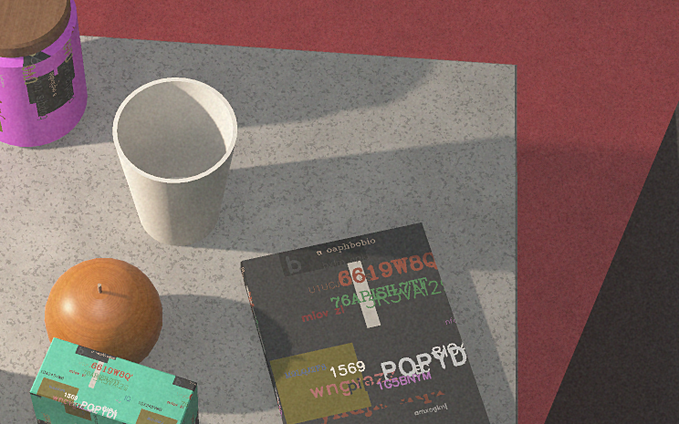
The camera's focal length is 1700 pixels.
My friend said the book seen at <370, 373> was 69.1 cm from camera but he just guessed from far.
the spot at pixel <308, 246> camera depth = 125 cm
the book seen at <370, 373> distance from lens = 120.3 cm
